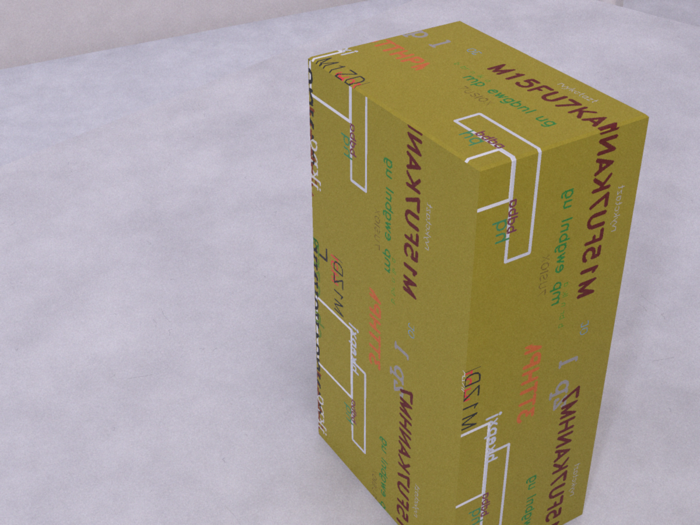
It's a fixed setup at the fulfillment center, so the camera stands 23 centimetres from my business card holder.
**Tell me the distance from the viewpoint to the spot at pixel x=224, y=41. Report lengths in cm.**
244

